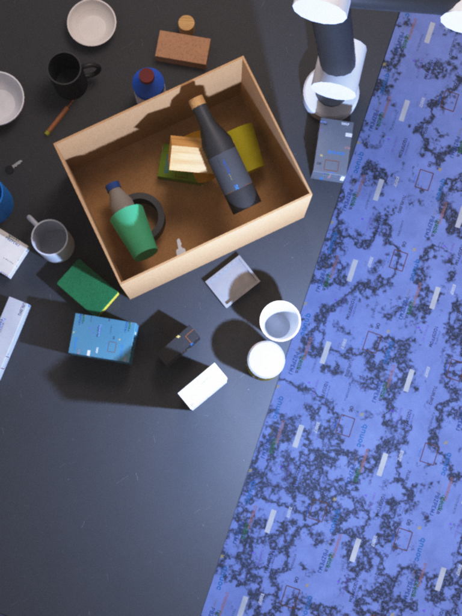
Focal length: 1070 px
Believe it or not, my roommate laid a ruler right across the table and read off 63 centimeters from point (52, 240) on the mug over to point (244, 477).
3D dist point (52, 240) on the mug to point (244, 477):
63 centimeters.
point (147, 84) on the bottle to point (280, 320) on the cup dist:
55 centimeters.
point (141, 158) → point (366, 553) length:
129 centimeters.
